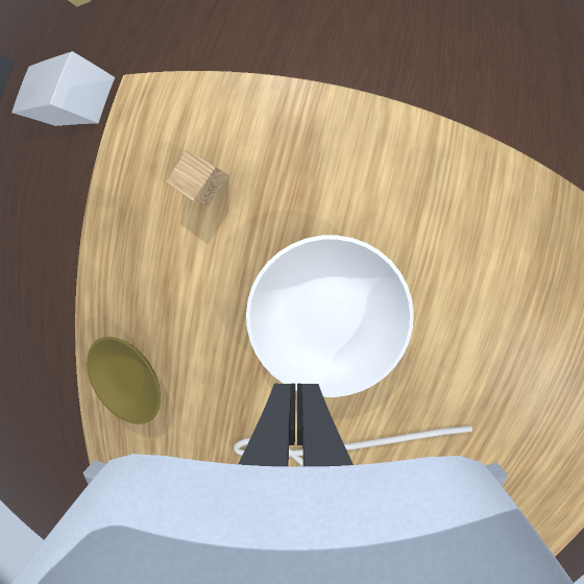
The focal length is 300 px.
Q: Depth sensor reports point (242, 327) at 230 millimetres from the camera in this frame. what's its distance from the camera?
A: 230 millimetres.
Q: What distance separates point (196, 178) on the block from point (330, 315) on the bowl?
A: 136 millimetres.
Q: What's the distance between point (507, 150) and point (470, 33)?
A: 988 millimetres.
